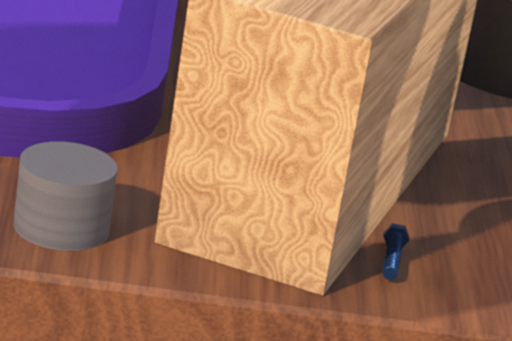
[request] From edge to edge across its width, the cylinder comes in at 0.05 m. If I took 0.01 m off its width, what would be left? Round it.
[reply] 0.04 m.
